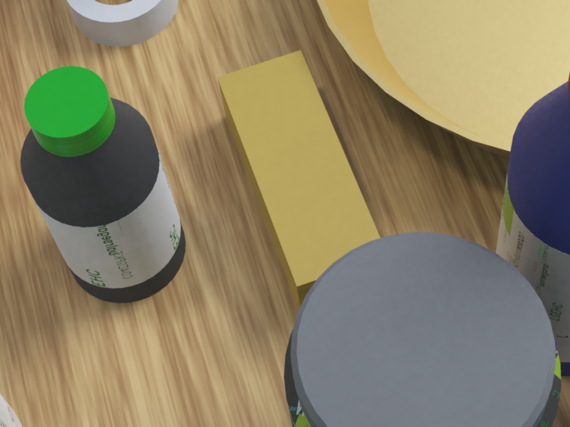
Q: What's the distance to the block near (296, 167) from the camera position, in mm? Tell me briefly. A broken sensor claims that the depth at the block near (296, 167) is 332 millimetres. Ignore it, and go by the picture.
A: Close to 538 millimetres.
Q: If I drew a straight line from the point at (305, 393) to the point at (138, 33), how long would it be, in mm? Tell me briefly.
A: roughly 264 millimetres
